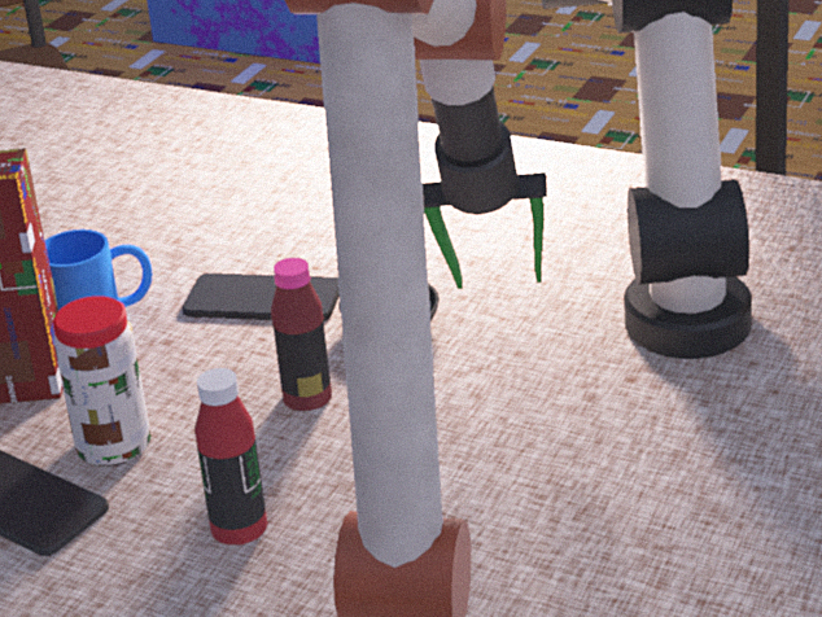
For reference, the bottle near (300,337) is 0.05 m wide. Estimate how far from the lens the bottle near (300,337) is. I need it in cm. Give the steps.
True size = 5.0 cm (from the question)
Opposite edges: (274, 337), (324, 330)
Size in pixels = √((324 − 274)² + (337 − 330)²) = 50 px
Focal length ≈ 1750 px
Distance from the camera = focal length × true size / size in pixels = 1750 × 5.0 / 50 = 175.0 cm
